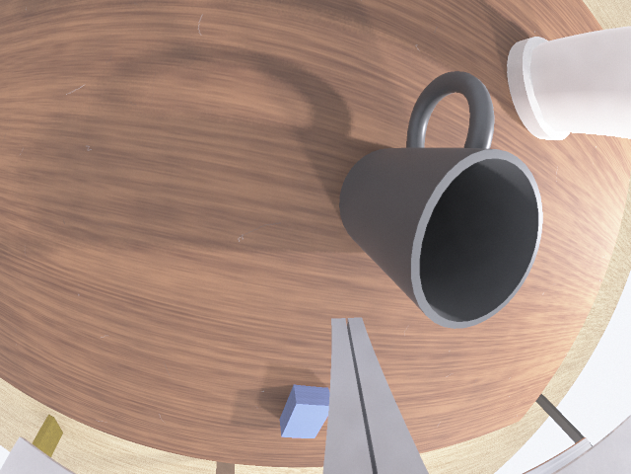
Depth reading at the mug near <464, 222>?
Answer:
approximately 0.134 m
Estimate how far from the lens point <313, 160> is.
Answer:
approximately 0.148 m
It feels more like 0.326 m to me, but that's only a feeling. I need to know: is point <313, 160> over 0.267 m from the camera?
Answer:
no
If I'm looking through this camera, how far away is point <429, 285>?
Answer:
approximately 0.12 m
